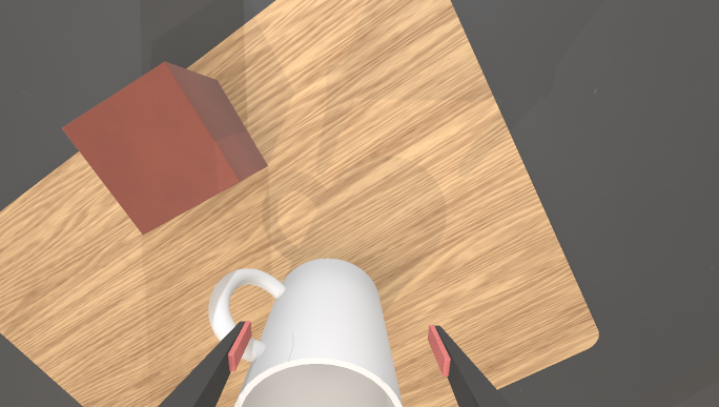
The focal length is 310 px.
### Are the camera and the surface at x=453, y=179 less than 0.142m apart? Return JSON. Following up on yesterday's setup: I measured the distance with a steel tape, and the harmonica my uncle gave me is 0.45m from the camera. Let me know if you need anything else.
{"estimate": false}

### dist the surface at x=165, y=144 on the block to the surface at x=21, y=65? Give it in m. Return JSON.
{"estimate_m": 0.138}

